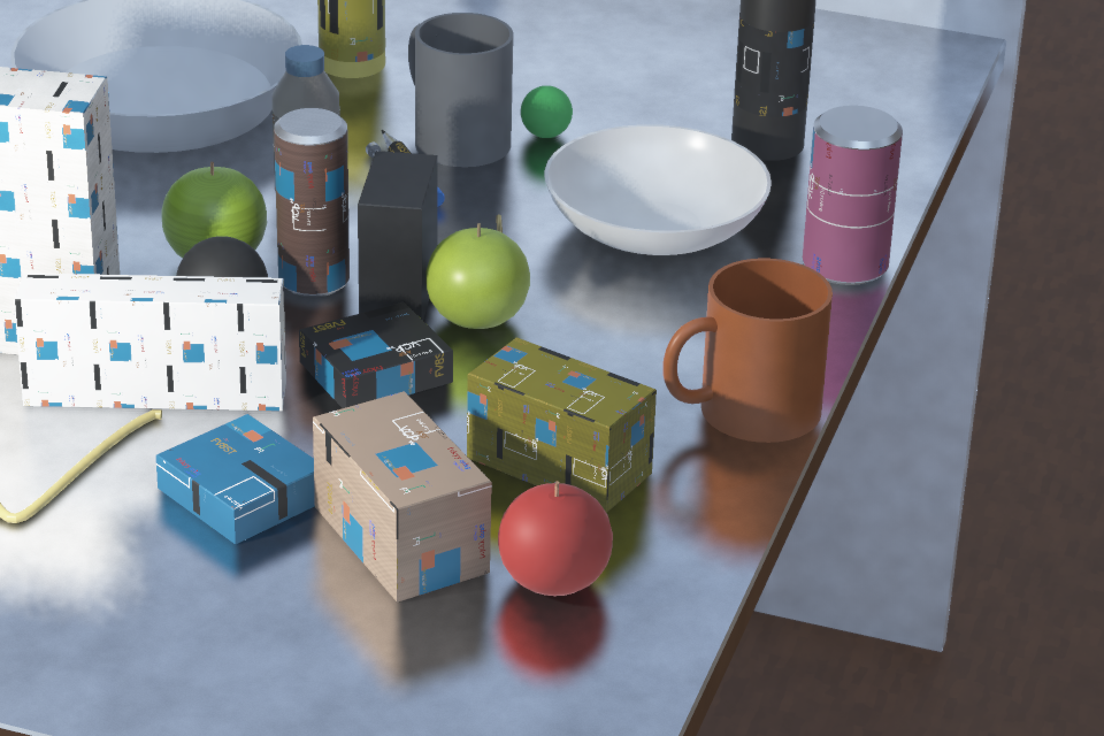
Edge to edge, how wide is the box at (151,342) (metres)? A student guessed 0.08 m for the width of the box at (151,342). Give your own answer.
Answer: Approximately 0.09 m.
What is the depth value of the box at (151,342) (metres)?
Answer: Approximately 1.94 m.
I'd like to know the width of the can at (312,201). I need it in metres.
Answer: Approximately 0.05 m.
